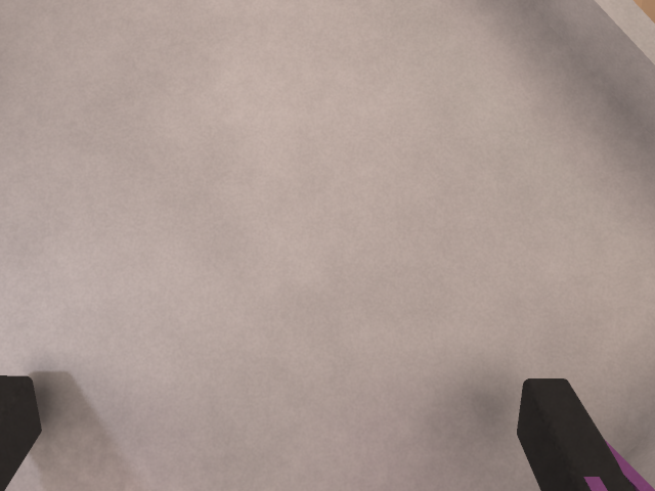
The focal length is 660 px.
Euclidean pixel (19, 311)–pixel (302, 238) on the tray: 6.9 centimetres
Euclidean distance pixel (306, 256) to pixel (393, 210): 2.4 centimetres
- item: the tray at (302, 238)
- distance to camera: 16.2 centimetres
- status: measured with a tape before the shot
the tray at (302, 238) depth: 16.2 centimetres
